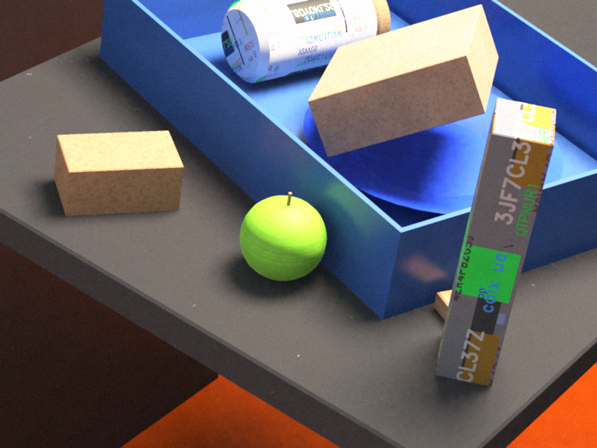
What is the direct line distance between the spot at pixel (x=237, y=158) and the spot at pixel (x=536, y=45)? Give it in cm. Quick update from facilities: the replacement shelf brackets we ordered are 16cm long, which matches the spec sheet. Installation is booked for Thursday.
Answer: approximately 29.9cm
